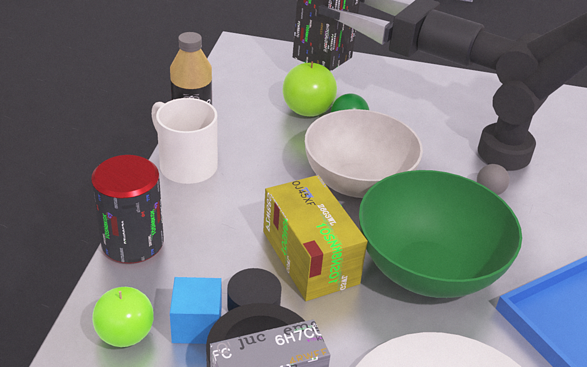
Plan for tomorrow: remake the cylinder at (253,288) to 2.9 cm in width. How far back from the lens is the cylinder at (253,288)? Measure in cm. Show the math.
True size ≈ 5.9 cm
Opposite edges: (227, 291), (280, 284)
Apparent size = √((280 − 227)² + (291 − 284)²) = 53 px
Focal length ≈ 750 px
Depth = focal length × true size / apparent size = 750 × 5.9 / 53 = 83.5 cm
